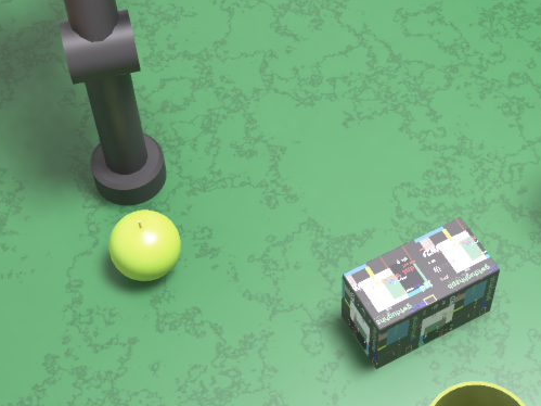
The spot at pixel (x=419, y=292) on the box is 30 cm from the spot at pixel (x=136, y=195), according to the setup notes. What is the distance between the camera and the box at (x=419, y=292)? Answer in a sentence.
The box at (x=419, y=292) is at a depth of 98 cm.

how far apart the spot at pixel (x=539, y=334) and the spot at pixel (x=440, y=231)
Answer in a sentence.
The straight-line distance between the spot at pixel (x=539, y=334) and the spot at pixel (x=440, y=231) is 13.3 cm.

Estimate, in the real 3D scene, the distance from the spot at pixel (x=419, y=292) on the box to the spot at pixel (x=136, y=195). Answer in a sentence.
The spot at pixel (x=419, y=292) on the box and the spot at pixel (x=136, y=195) are 30 cm apart.

